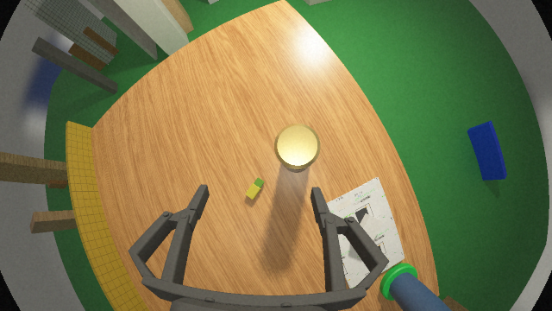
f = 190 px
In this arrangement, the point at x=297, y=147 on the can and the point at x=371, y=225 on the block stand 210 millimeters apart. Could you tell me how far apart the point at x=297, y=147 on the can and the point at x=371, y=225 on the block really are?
I get 210 millimeters.
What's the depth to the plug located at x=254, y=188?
Depth: 331 millimeters.
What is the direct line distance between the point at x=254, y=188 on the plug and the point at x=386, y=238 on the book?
I get 278 millimeters.
